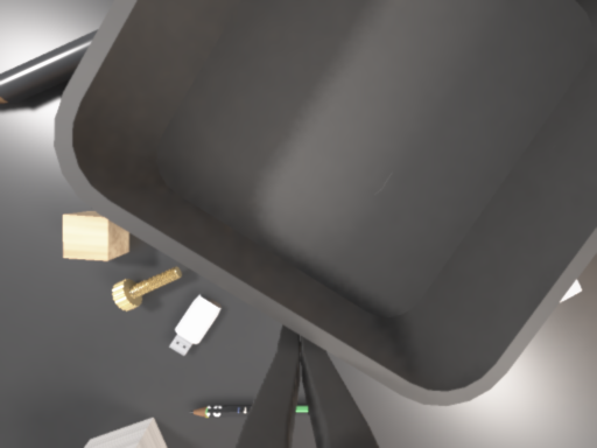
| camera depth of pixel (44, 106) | 20.4 cm |
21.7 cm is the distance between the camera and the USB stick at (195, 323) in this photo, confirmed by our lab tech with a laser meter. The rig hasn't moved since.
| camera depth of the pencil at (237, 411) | 22.6 cm |
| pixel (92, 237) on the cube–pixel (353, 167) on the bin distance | 16.4 cm |
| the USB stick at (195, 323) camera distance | 21.7 cm |
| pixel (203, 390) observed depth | 23.1 cm |
